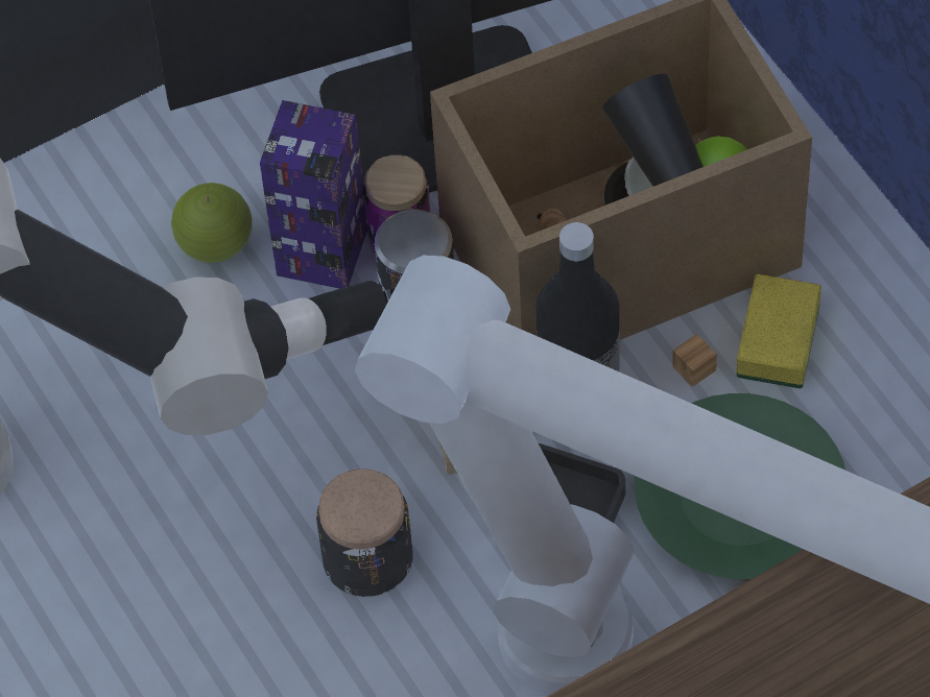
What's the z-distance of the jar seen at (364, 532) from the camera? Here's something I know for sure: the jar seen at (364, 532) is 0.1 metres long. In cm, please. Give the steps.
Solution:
Real size ≈ 10.0 cm (as stated)
Edge pixels: (356, 470), (373, 595)
Size in pixels = √((373 - 356)² + (595 - 470)²) = 126 px
Focal length ≈ 3420 px
Distance from the camera = focal length × real size / size in pixels = 3420 × 10.0 / 126 = 271.4 cm
